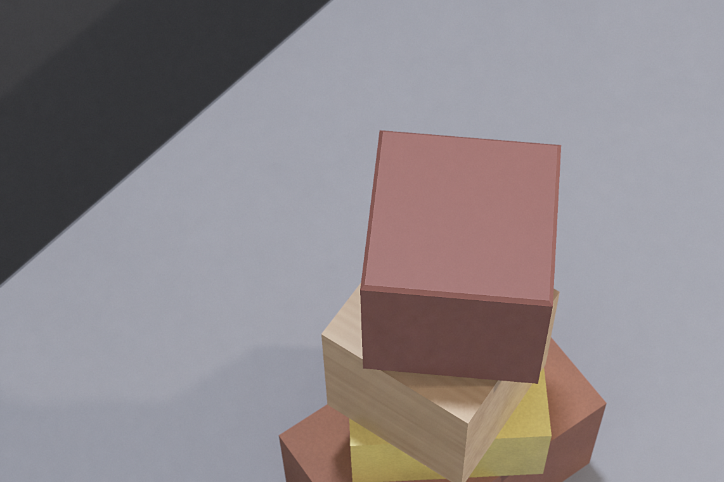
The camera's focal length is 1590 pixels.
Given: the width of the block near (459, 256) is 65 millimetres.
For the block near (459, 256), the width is 65 millimetres.
